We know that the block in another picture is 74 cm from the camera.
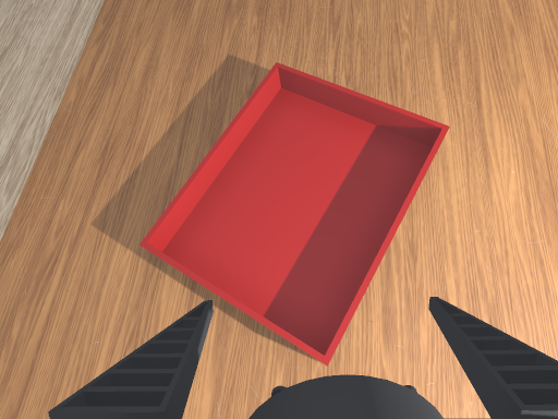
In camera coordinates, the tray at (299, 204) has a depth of 42.2 cm.
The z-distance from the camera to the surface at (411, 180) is 41.7 cm.
